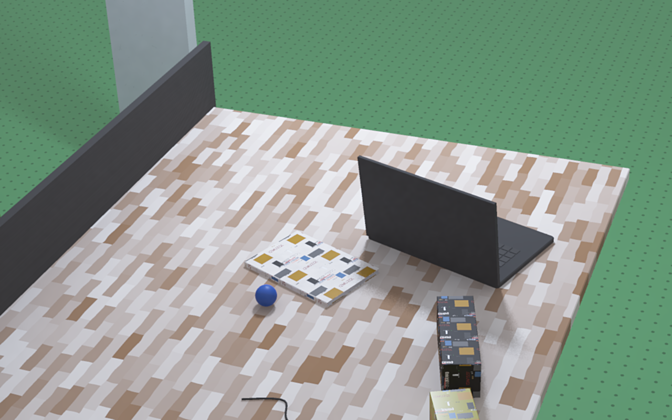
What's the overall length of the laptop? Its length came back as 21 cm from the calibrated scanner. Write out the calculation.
Actual size ≈ 21.0 cm (your figure)
Answer: 21.0 cm
